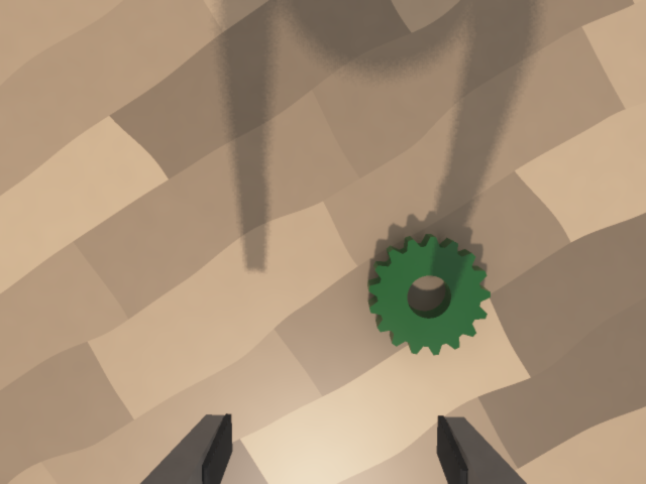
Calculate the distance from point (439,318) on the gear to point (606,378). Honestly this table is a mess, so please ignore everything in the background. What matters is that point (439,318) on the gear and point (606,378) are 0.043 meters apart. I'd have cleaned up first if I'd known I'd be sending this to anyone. 0.043 meters
